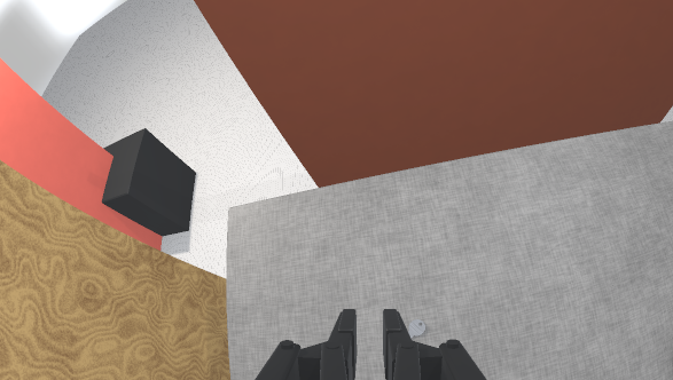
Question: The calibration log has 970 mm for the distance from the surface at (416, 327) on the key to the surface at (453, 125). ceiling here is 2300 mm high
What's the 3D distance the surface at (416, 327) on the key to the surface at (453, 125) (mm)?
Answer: 970 mm

